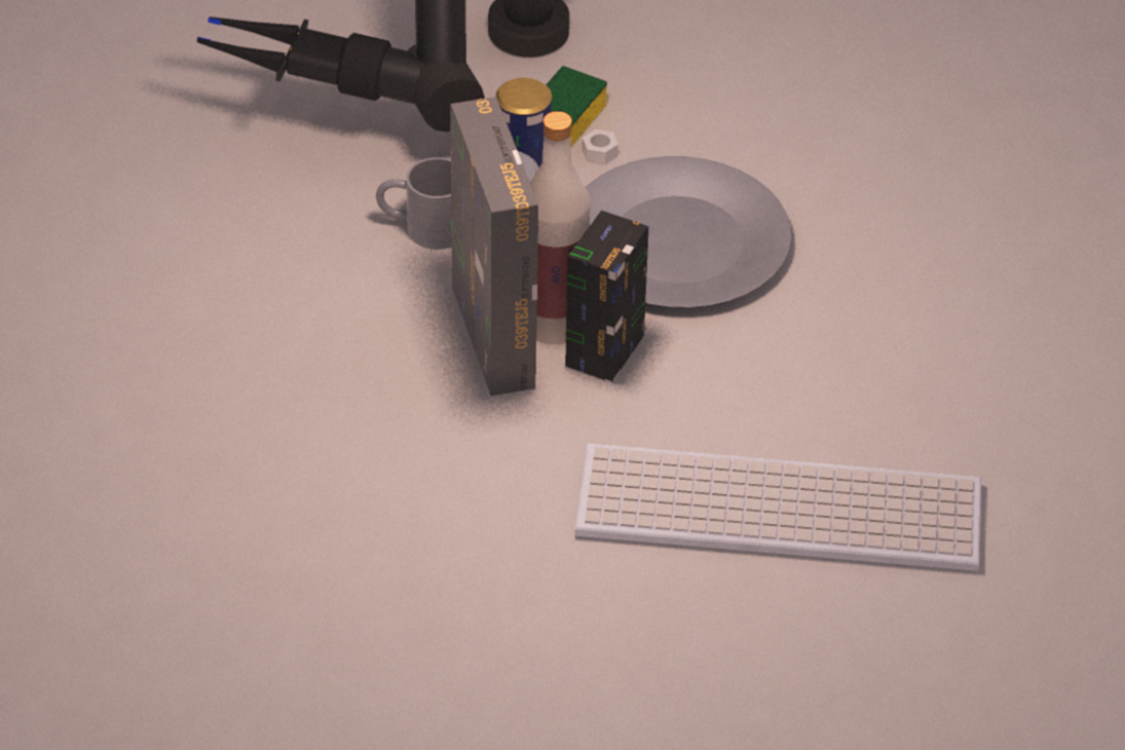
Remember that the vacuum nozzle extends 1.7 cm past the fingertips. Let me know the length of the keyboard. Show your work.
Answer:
Depth ~ 374.7 cm
Opposite edges: (581, 489), (979, 524)
Apparent span = sqrt((979 - 581)**2 + (524 - 489)**2) = 400 px
Focal length ~ 3470 px
Actual span = depth * apparent span / focal length = 374.7 * 400 / 3470 = 43.2 cm
